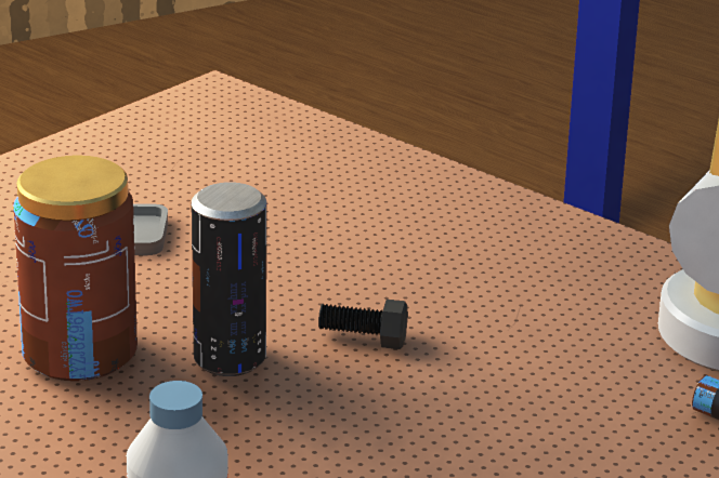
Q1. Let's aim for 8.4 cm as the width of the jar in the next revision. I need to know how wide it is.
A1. 8.1 cm

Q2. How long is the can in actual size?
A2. 14 cm

